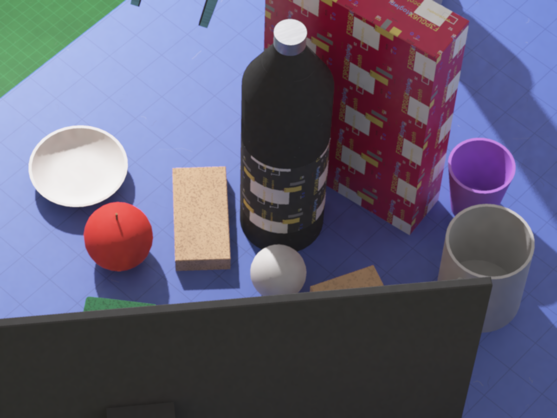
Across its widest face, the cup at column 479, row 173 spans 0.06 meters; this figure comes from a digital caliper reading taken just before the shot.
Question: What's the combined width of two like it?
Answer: 0.12 meters

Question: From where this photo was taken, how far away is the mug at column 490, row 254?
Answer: approx. 1.68 meters

